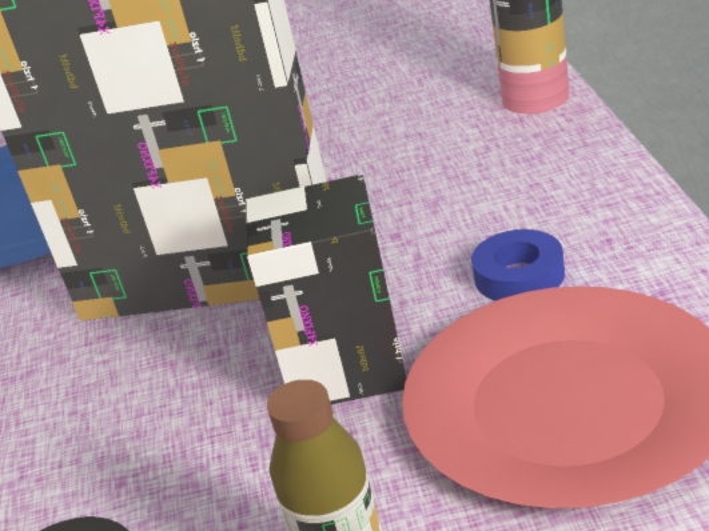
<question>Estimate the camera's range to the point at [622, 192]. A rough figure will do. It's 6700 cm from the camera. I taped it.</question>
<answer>It looks closer to 88 cm, so I'd double-check that 6700 cm.</answer>
